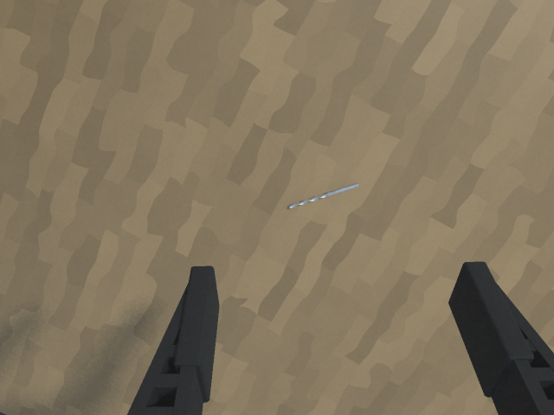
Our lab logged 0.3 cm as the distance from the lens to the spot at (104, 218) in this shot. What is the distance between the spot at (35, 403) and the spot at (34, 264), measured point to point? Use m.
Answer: 0.122 metres.
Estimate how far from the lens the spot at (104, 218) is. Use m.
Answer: That 0.3 cm doesn't fit this picture. I'd estimate 0.305 metres.
